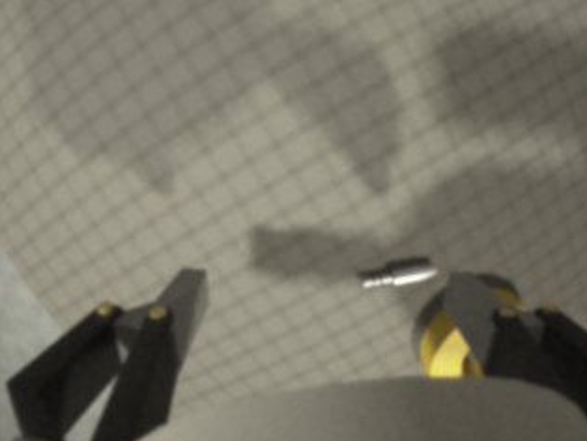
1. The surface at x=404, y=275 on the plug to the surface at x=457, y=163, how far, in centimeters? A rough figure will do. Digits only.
6
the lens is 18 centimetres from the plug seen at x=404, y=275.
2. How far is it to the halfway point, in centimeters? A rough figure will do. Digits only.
9
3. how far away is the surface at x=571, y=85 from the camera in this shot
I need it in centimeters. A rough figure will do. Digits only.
16
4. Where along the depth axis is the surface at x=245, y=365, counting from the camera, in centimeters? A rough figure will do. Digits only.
20
